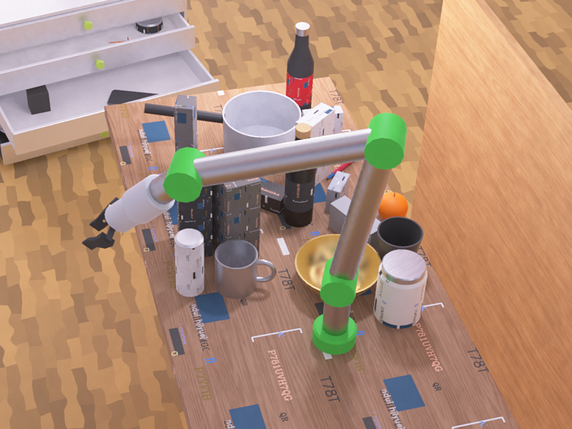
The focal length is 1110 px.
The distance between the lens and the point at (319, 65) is 12.7 ft.
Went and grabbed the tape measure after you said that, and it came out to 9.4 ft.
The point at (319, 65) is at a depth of 9.4 ft.
